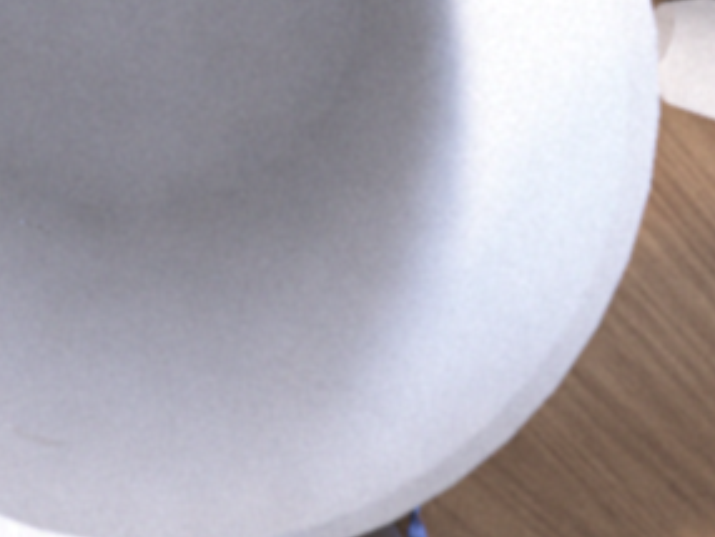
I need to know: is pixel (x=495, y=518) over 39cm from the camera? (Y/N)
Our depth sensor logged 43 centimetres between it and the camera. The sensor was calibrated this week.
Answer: Y
